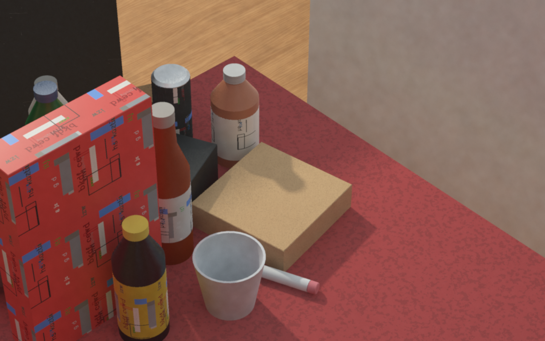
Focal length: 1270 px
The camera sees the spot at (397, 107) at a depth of 2.02 meters.
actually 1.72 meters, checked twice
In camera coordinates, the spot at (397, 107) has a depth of 1.72 meters.
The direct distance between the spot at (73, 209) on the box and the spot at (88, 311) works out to 0.14 meters.
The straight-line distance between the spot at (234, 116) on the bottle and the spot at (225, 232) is 0.18 meters.
